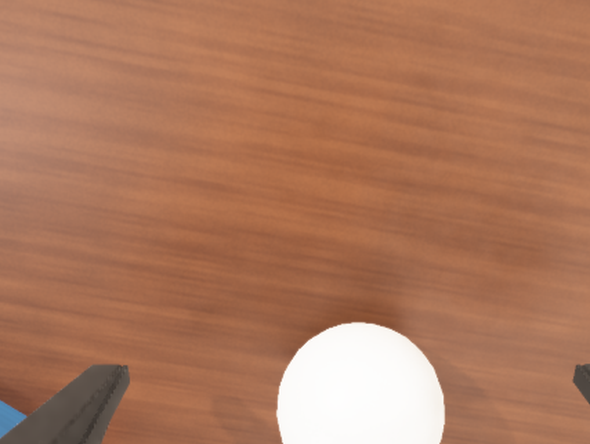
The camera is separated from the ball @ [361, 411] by 107 mm.
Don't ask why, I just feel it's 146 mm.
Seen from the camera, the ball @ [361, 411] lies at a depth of 107 mm.
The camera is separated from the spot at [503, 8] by 114 mm.
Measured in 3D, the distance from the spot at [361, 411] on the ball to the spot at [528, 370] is 63 mm.
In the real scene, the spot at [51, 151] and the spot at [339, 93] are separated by 70 mm, point to point.
